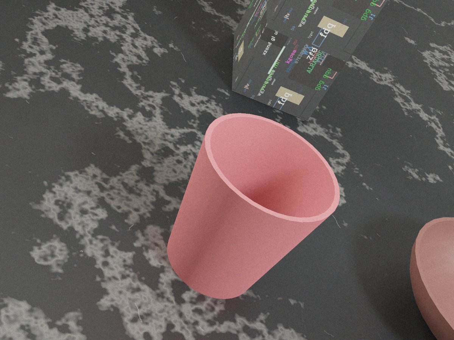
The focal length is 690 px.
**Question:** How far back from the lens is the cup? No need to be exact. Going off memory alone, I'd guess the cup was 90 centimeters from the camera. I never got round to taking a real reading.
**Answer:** About 34 centimeters.

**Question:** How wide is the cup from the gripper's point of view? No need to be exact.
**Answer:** About 7 centimeters.

